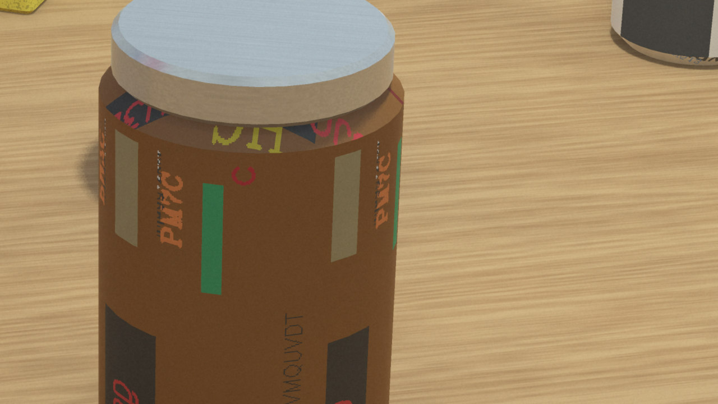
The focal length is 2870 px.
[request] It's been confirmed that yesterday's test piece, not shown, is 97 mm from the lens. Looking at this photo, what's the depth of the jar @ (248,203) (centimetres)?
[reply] 78.1 cm
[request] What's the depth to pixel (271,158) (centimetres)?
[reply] 77.6 cm
